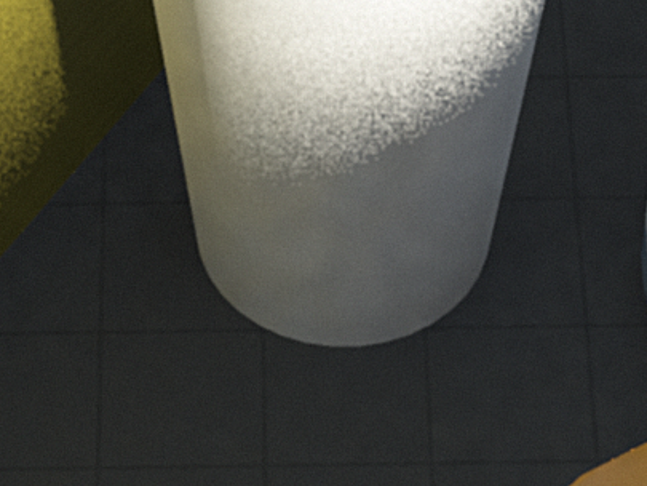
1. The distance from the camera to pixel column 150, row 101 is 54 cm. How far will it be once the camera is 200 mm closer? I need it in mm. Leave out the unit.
340
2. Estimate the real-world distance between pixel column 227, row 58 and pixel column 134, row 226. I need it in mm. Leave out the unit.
69
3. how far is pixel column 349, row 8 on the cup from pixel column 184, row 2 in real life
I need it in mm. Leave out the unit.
26
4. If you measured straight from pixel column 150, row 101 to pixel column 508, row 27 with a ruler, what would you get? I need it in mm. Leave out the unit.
91
